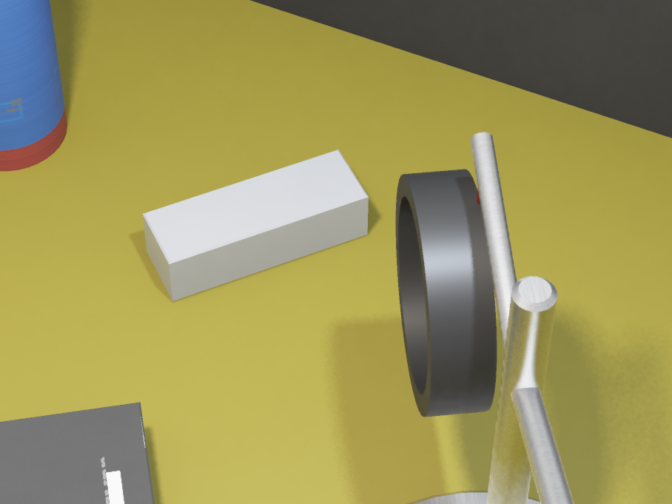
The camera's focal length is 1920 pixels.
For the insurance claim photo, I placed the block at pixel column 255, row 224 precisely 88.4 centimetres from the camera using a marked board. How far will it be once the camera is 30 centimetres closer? That would be 58.4 centimetres.
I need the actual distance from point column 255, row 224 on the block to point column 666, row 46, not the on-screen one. I get 21.7 centimetres.
